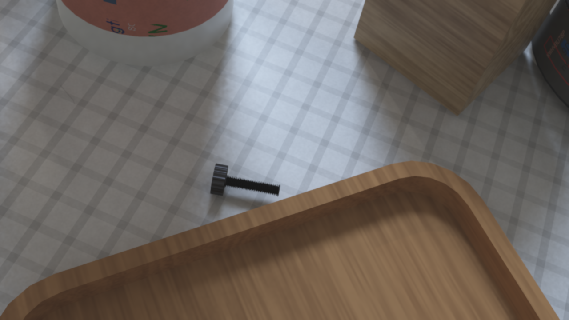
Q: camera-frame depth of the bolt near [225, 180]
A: about 20.6 cm
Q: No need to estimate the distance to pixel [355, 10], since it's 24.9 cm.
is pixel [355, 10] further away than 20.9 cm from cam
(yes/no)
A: yes
